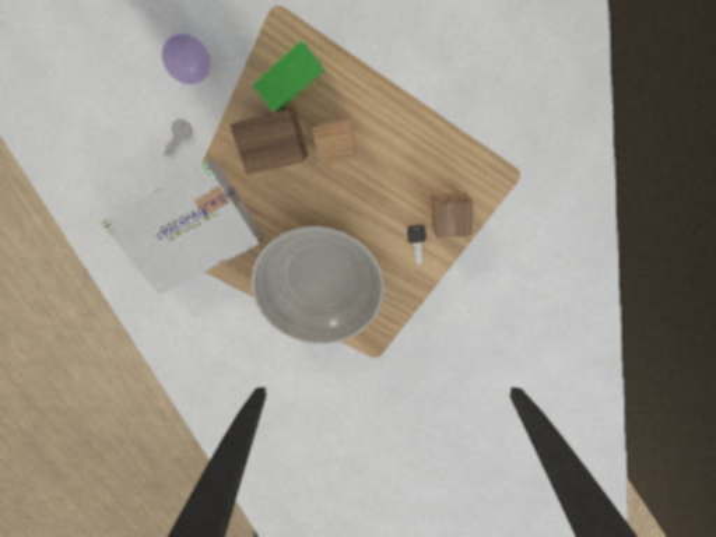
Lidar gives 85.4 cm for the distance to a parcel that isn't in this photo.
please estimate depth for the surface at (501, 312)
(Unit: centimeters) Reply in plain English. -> Approximately 47.4 cm.
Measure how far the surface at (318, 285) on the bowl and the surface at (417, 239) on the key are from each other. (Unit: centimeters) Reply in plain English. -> Around 12.2 cm.
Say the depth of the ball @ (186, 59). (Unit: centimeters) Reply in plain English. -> Around 33.1 cm.
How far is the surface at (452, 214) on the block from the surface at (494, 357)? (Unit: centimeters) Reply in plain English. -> About 21.3 cm apart.
